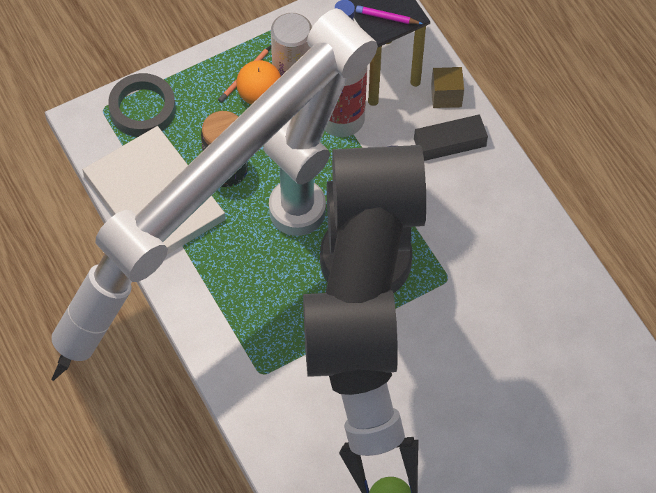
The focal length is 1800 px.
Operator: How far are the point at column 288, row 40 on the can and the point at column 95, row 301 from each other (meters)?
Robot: Close to 0.6m.
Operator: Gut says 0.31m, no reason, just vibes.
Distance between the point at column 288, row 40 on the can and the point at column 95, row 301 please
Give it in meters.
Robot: Around 0.6m, point to point.
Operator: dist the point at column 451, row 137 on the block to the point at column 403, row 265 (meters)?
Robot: Around 0.25m.
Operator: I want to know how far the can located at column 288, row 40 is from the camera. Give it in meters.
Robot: It's about 2.87m away.
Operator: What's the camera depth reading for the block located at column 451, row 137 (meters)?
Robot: Somewhere near 2.89m.
